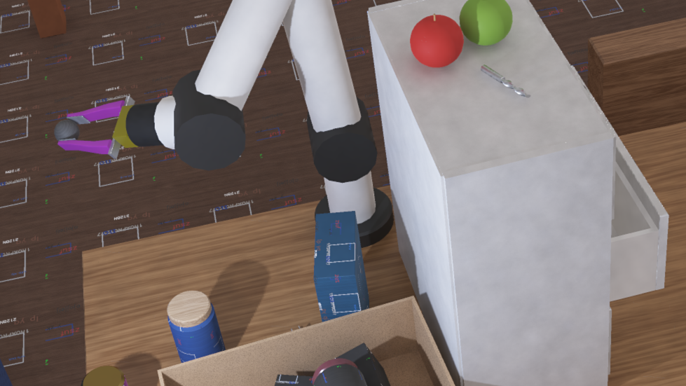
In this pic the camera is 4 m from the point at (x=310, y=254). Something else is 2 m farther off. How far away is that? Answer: 6 m.
